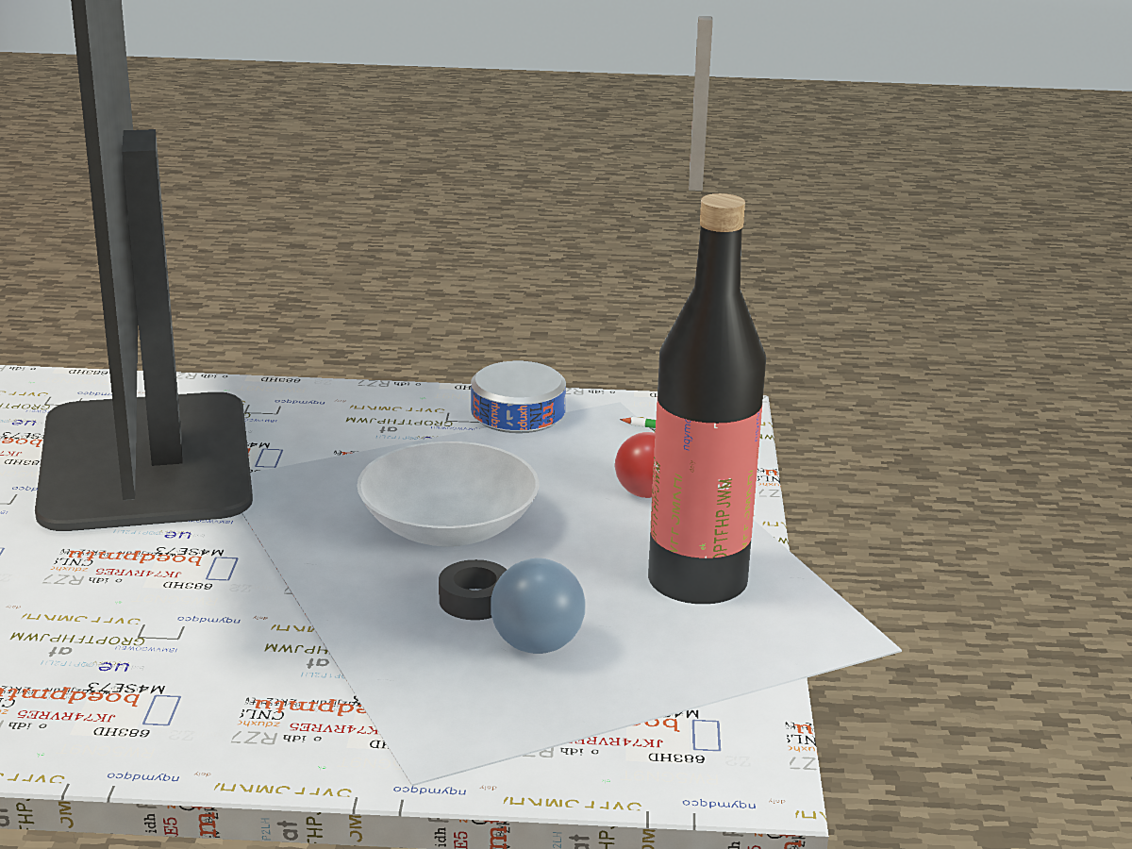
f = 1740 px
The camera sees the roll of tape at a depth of 51 in.
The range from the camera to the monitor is 54.8 in.
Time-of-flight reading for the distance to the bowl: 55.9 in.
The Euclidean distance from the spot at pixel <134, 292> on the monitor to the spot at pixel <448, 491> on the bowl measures 11.7 in.
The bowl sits 55.9 in from the camera.
